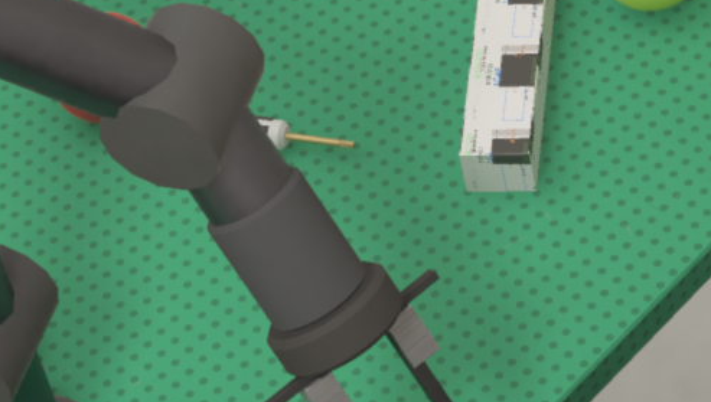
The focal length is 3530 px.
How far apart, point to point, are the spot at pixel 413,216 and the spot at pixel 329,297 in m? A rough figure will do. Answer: The segment joining the spot at pixel 413,216 and the spot at pixel 329,297 has a length of 0.3 meters.
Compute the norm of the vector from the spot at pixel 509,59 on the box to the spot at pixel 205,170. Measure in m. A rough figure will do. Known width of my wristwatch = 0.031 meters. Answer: A straight line from the spot at pixel 509,59 on the box to the spot at pixel 205,170 would be 0.4 meters long.
